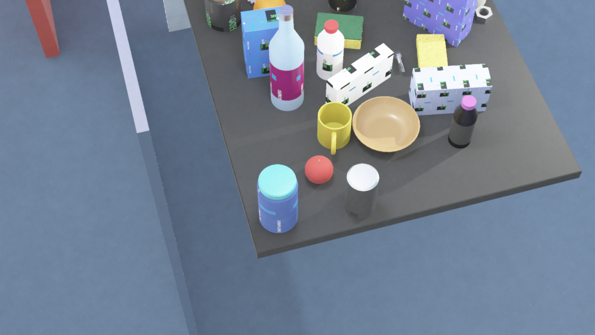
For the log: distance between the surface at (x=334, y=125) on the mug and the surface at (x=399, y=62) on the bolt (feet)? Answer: I'd say 0.8 ft.
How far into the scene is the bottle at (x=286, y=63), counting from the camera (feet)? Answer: The depth is 6.5 ft.
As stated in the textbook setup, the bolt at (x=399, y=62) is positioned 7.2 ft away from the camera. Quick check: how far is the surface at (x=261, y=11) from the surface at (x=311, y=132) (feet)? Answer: 1 ft
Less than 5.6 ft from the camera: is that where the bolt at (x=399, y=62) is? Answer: no
